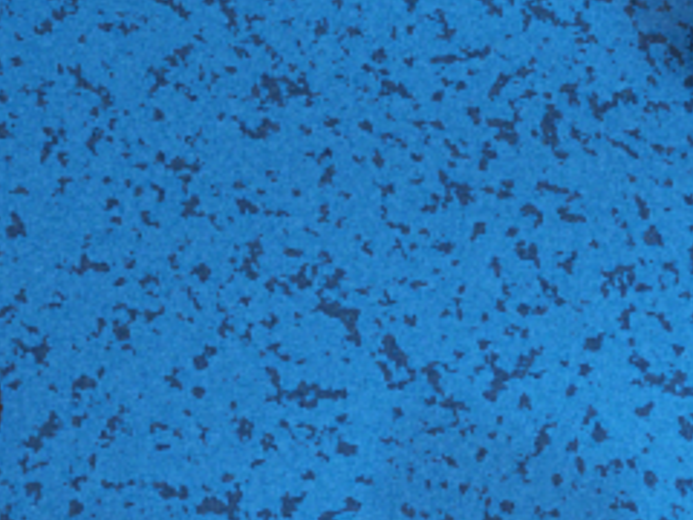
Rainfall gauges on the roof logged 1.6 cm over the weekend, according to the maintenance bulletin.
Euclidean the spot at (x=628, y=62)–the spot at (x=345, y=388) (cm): 8.1
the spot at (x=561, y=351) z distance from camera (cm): 23.5
